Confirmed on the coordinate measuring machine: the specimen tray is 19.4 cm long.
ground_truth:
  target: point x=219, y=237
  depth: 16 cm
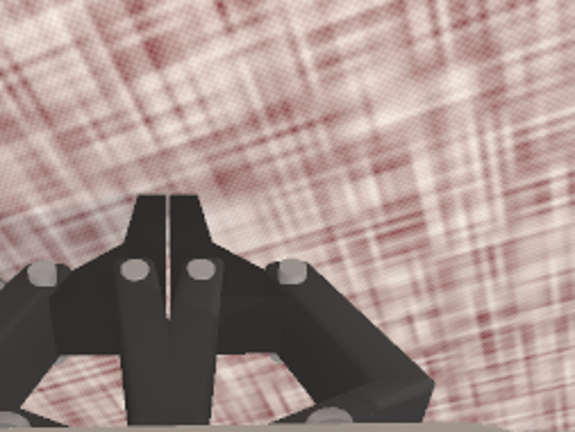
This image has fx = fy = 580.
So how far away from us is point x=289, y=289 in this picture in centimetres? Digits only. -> 12.2
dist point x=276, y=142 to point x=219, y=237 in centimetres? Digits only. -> 3.3
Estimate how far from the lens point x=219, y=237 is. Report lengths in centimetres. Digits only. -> 16
